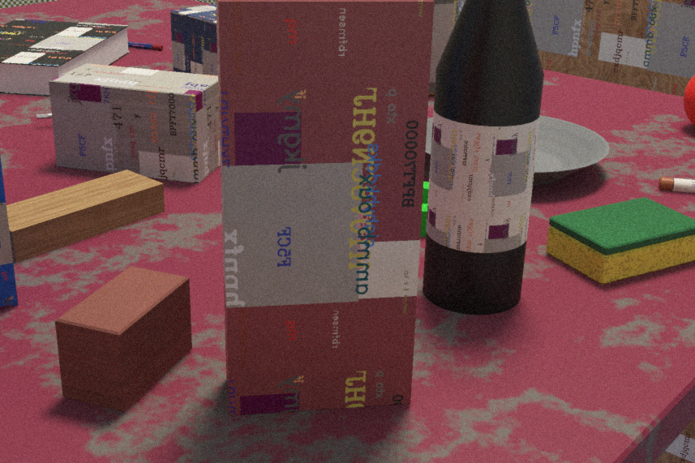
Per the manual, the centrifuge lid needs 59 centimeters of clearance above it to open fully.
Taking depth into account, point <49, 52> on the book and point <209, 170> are 33.3 centimeters apart.
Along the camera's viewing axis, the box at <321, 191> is 44.1 centimeters out.
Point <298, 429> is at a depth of 47.1 centimeters.
